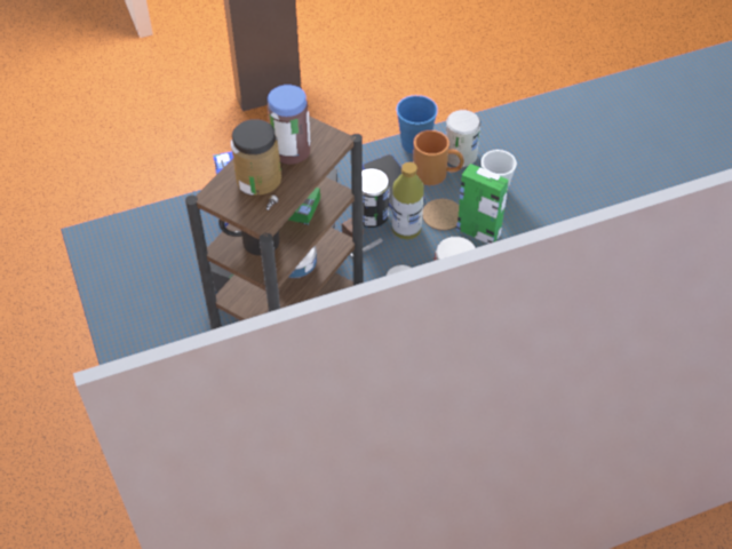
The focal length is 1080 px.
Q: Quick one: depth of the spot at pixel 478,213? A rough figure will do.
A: Estimated at 2.2 meters.
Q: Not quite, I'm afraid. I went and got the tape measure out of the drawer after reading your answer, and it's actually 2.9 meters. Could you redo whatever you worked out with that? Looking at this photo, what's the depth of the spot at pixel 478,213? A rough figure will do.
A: 2.9 meters.
